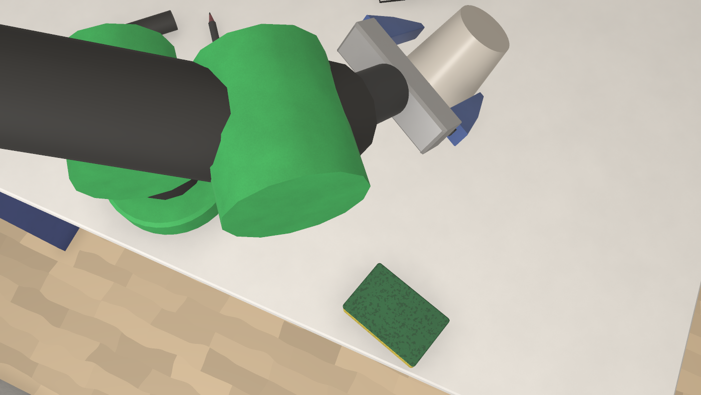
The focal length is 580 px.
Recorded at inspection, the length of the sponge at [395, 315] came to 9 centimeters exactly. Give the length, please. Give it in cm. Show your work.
Actual span = 9.0 cm (as stated)
So the length is 9.0 cm.
